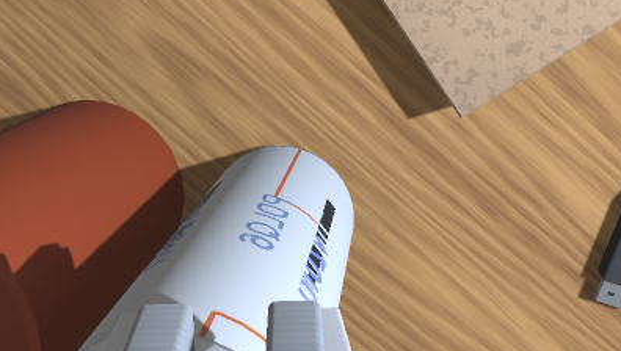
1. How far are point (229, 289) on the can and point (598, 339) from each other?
The distance from point (229, 289) on the can to point (598, 339) is 17 centimeters.
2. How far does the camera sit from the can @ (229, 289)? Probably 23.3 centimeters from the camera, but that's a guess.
The can @ (229, 289) has a depth from the camera of 14.9 centimeters.
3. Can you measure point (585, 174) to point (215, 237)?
The 3D distance between point (585, 174) and point (215, 237) comes to 14 centimeters.
